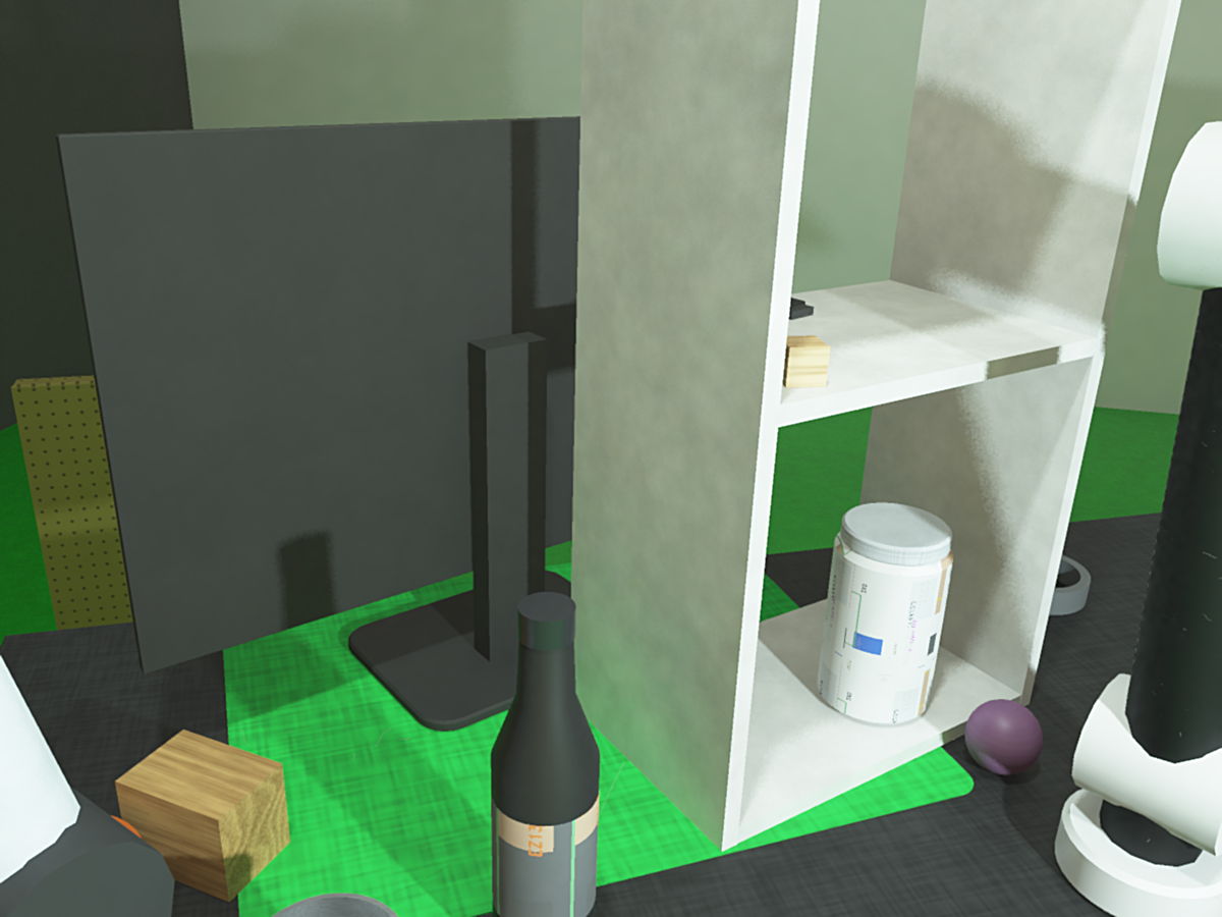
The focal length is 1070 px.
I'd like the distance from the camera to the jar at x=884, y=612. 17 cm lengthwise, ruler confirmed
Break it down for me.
Physical size ≈ 17.0 cm (given)
Opposite edges: (872, 723), (899, 504)
Size in pixels = √((899 - 872)² + (723 - 504)²) = 221 px
Distance = focal length × physical size / size in pixels = 1070 × 17.0 / 221 = 82.3 cm
